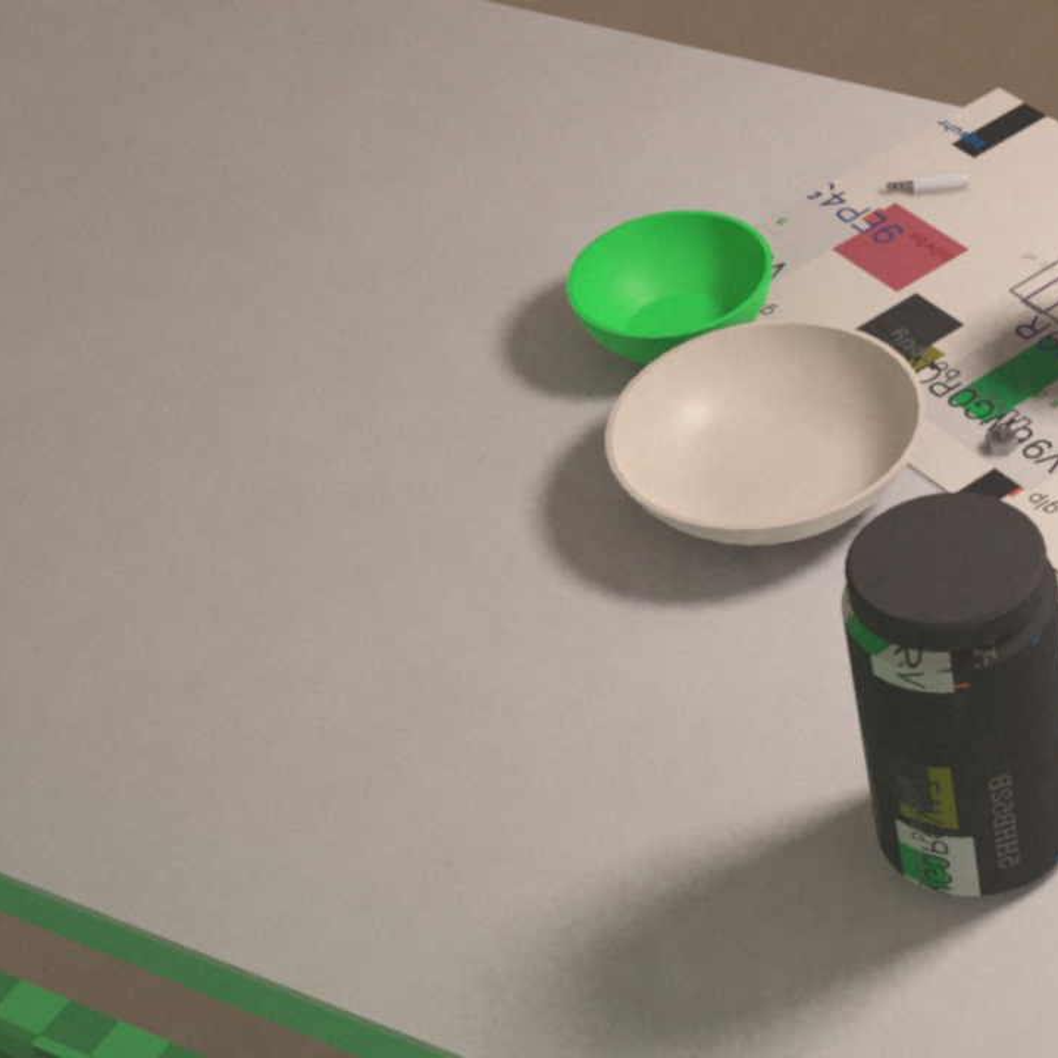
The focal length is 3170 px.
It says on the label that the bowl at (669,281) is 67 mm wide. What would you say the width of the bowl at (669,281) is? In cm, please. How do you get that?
Real size = 6.7 cm (given)
There's nothing to calculate: the width is 6.7 cm.
